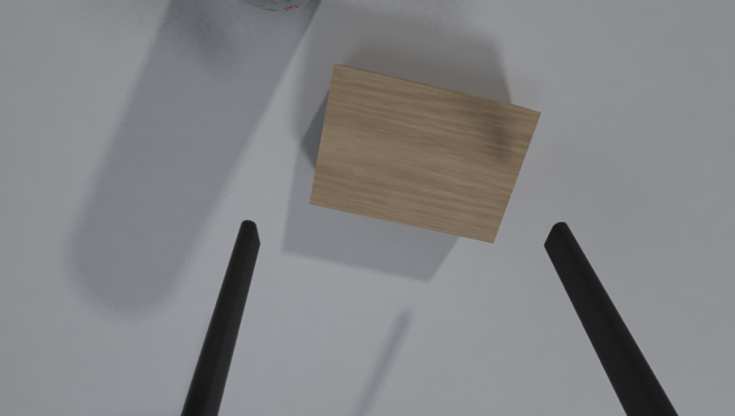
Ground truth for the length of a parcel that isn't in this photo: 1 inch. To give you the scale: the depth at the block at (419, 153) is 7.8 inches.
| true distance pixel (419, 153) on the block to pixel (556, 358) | 8.1 inches |
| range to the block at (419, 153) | 7.8 inches |
